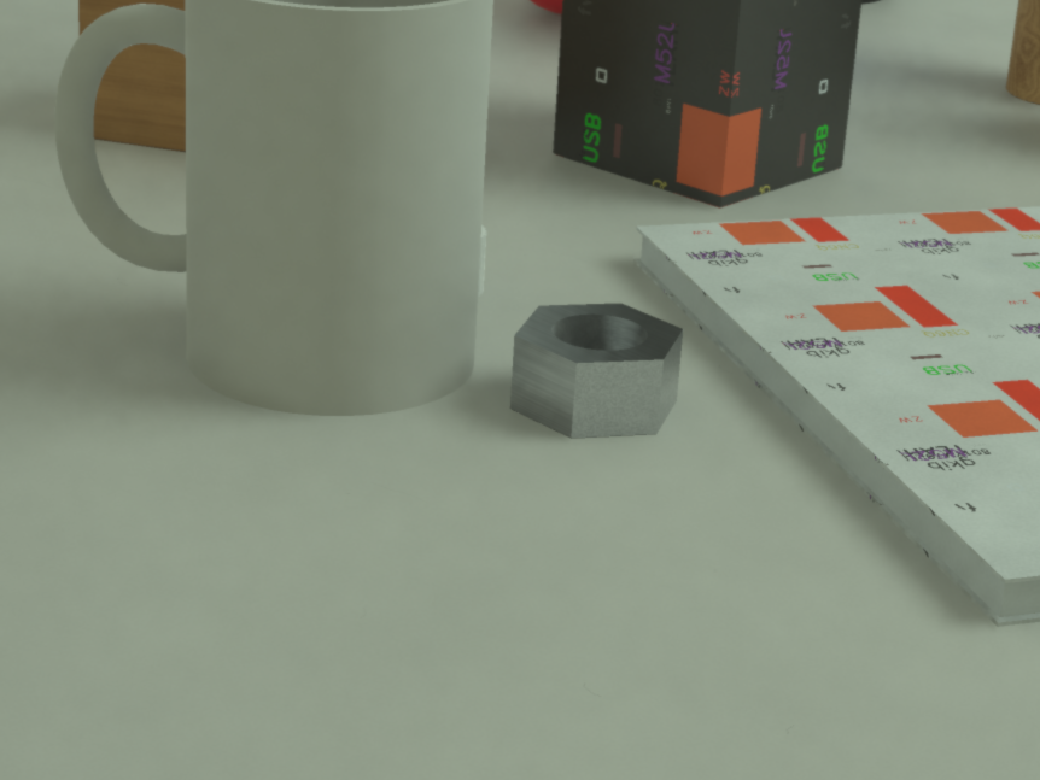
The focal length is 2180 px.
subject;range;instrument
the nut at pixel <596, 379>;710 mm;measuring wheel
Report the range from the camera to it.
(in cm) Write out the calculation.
Depth = 71.0 cm (as stated)
So the depth is 71.0 cm.
